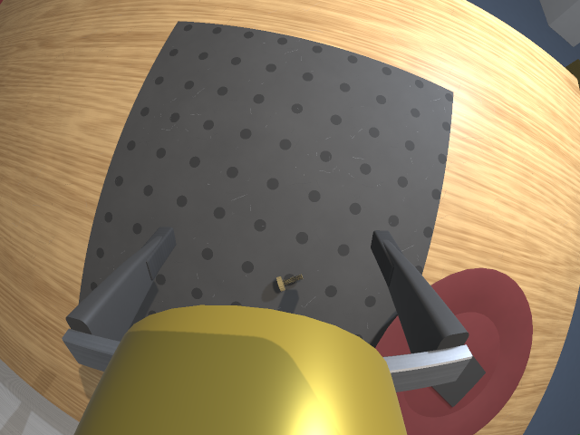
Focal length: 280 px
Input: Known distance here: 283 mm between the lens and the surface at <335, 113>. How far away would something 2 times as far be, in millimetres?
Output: 566
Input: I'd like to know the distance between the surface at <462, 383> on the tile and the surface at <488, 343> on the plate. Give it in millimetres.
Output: 61
